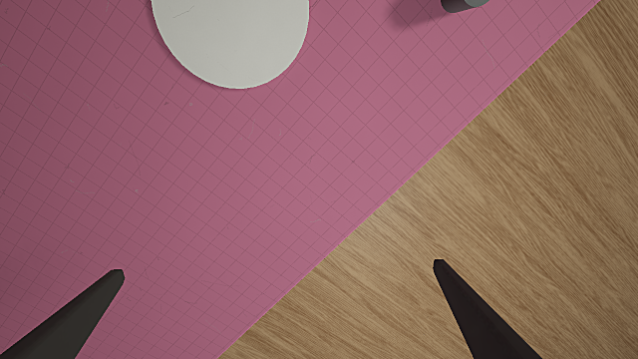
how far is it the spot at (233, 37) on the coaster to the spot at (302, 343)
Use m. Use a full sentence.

A straight line from the spot at (233, 37) on the coaster to the spot at (302, 343) would be 1.491 metres long.

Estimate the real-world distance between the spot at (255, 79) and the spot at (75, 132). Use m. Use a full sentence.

The Euclidean distance from the spot at (255, 79) to the spot at (75, 132) measures 0.139 metres.

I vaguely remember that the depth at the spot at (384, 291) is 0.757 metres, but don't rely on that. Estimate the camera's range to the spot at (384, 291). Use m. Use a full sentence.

The spot at (384, 291) has a depth from the camera of 1.339 metres.

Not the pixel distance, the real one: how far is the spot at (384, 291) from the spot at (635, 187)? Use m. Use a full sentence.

Going straight from the spot at (384, 291) to the spot at (635, 187) covers 1.038 metres.

